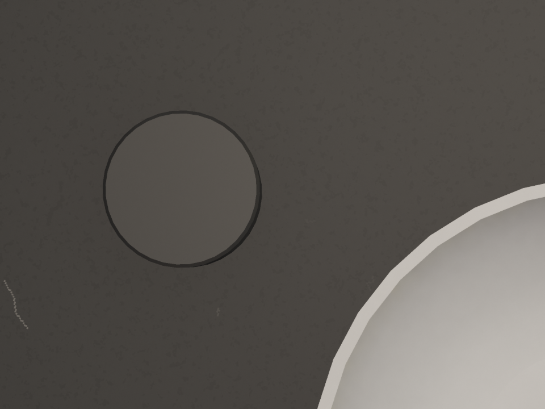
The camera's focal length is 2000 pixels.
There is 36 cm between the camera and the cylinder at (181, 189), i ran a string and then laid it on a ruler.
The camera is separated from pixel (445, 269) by 35.9 cm.
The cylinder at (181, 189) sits 36 cm from the camera.
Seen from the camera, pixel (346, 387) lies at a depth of 35.2 cm.
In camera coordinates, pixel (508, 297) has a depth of 37.1 cm.
